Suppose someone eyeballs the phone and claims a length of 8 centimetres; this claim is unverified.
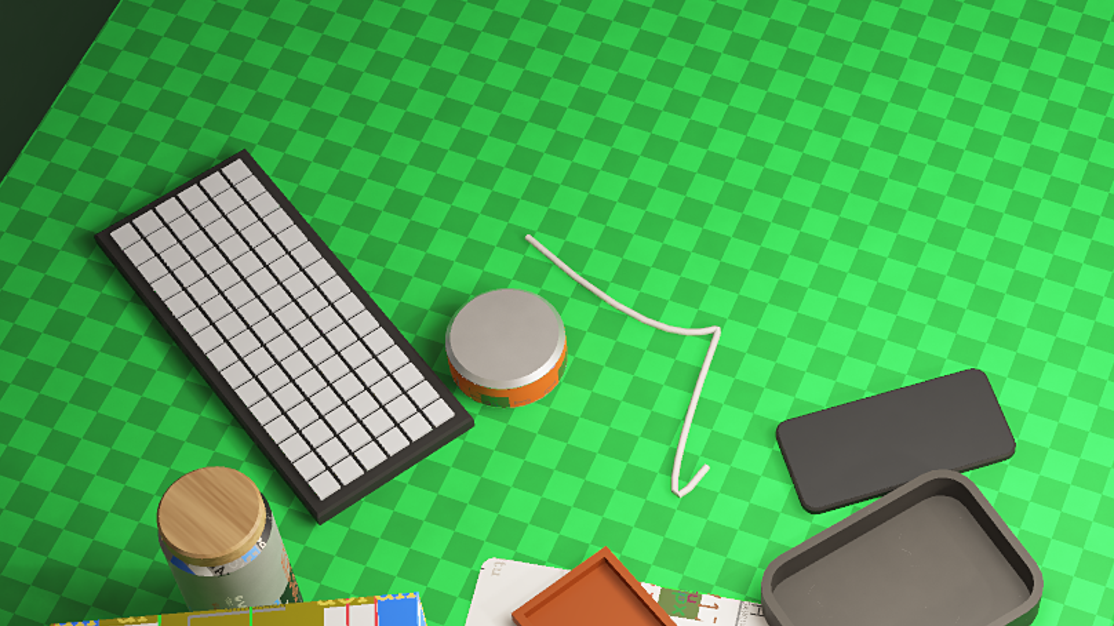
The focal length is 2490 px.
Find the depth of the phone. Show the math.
True size ≈ 15.9 cm
Edge pixels: (789, 470), (1001, 410)
Size in pixels = √((1001 − 789)² + (470 − 410)²) = 220 px
Distance from the camera = focal length × true size / size in pixels = 2490 × 15.9 / 220 = 180.0 cm
